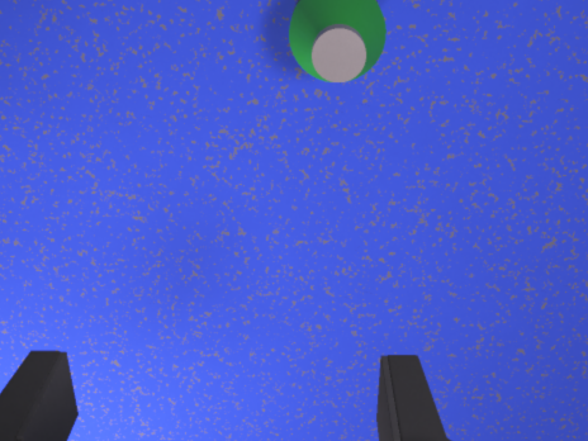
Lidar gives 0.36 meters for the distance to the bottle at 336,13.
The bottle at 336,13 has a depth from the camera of 0.36 meters.
